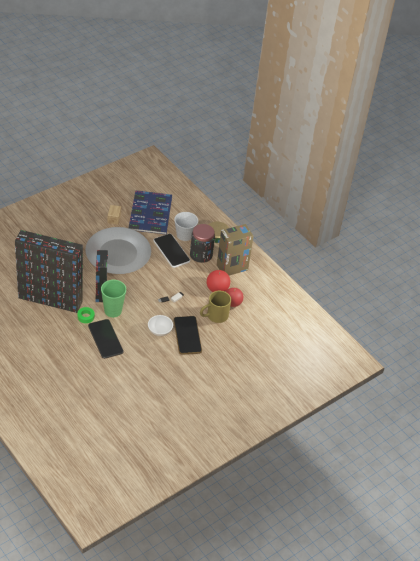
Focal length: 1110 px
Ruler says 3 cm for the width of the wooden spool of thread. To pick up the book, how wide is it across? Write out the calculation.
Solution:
Depth ≈ 408.6 cm
Edges: (131, 209), (169, 215)
Size in the image = √((169 − 131)² + (215 − 209)²) = 38 px
Actual size = depth × size in the image / focal length = 408.6 × 38 / 1110 = 14.0 cm
